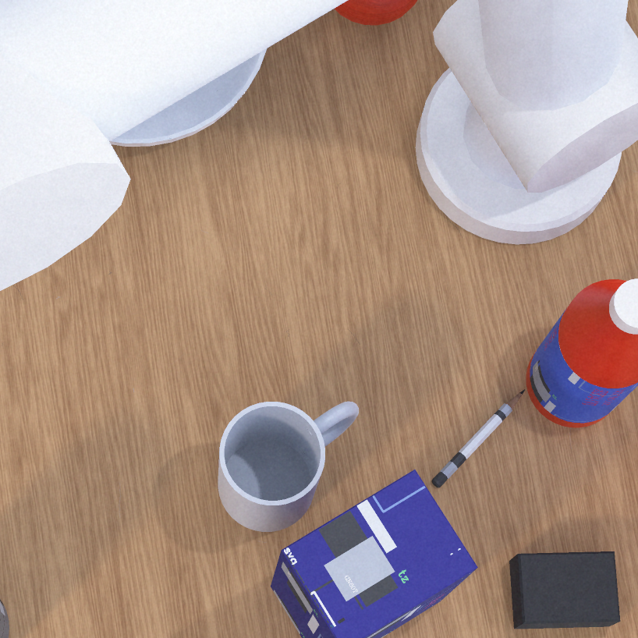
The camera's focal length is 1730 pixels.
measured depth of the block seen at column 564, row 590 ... 111 cm.
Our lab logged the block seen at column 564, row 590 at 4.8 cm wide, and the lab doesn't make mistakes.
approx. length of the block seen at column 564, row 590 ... 6.7 cm.
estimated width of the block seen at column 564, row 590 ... 4.8 cm.
